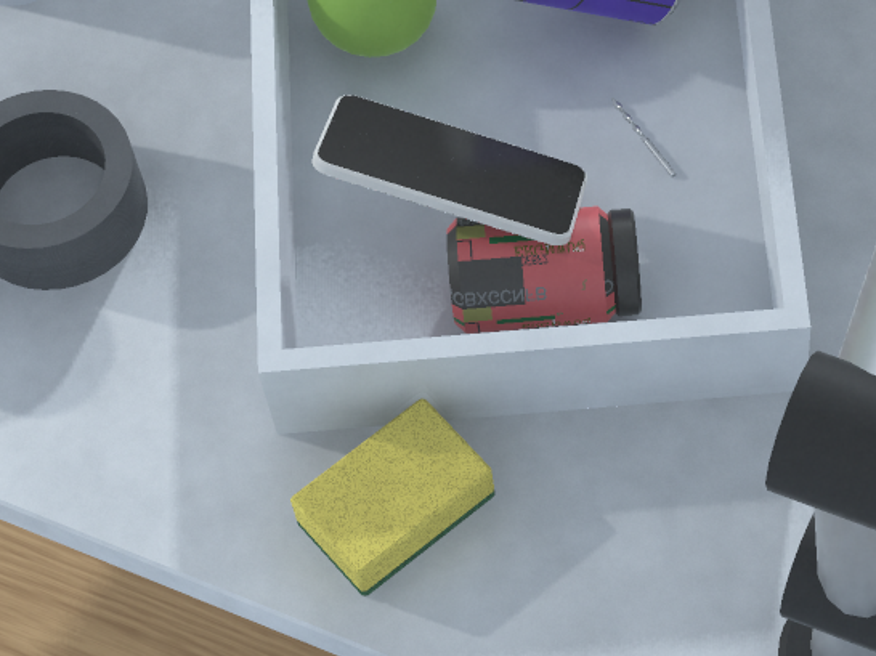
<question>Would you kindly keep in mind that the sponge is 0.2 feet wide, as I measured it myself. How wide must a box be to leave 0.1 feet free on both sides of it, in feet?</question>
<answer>0.4 feet</answer>
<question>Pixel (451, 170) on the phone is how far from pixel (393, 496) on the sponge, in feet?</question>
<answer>0.5 feet</answer>
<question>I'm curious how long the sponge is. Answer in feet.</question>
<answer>0.3 feet</answer>
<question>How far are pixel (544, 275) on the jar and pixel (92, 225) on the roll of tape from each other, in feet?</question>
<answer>0.8 feet</answer>
